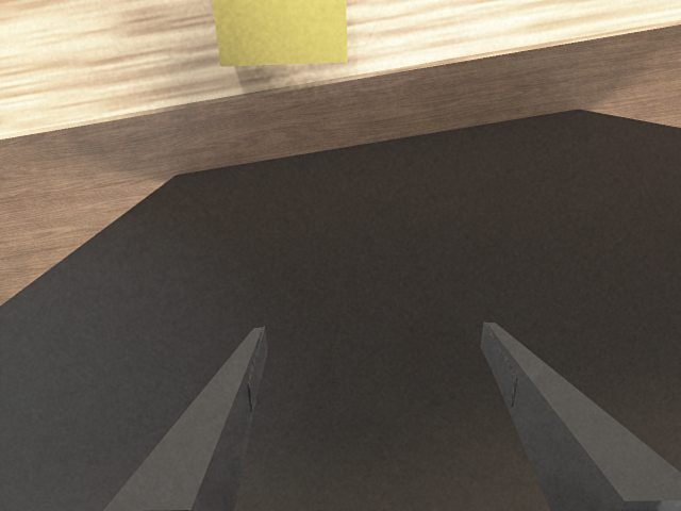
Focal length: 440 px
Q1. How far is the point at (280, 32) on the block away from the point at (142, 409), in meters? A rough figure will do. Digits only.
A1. 0.21

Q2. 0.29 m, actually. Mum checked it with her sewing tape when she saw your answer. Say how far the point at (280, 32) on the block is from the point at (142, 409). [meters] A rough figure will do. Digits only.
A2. 0.29

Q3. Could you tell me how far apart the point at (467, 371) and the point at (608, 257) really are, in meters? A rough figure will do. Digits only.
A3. 0.23

